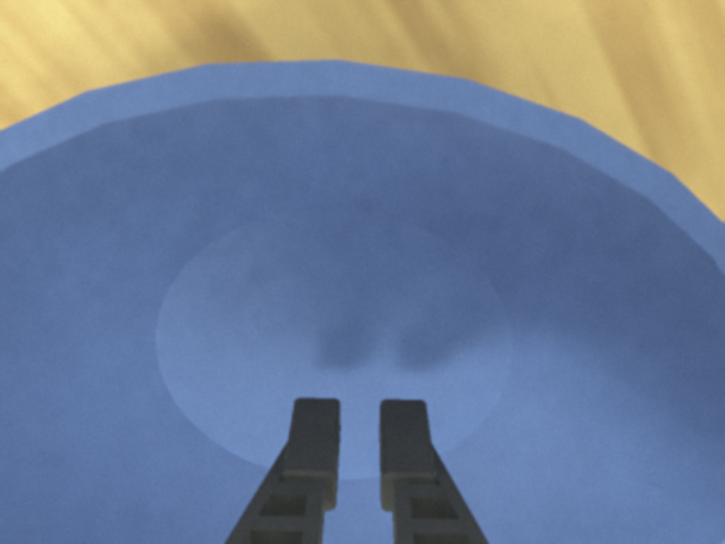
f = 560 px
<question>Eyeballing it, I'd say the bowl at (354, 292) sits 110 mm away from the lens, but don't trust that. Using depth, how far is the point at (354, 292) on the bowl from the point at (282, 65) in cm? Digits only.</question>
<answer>5.6</answer>
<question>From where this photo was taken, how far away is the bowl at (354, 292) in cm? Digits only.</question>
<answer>9.9</answer>
